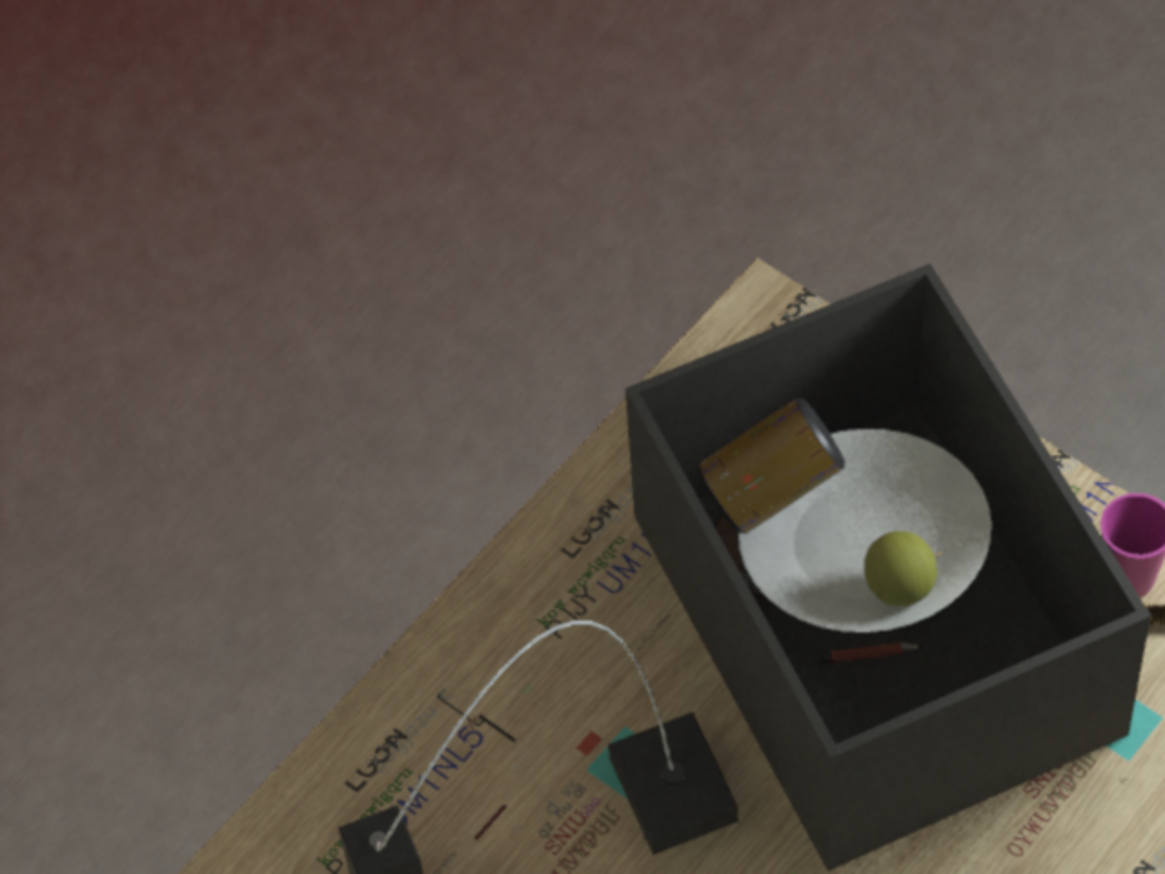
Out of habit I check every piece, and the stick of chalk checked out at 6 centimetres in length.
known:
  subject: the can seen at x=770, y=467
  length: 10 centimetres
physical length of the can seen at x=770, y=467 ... 10 centimetres.
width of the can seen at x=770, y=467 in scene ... 6 centimetres.
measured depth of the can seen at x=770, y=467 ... 263 centimetres.
